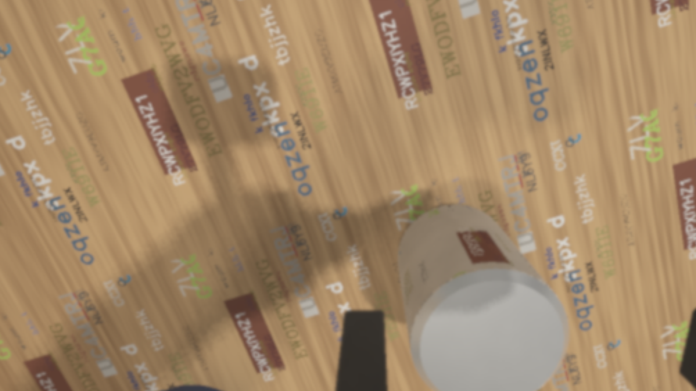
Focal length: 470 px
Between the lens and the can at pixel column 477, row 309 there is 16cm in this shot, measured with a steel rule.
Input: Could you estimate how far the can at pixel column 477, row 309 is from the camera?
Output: 16cm
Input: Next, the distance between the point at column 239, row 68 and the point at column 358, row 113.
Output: Around 6cm
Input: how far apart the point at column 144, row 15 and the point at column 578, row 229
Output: Around 24cm
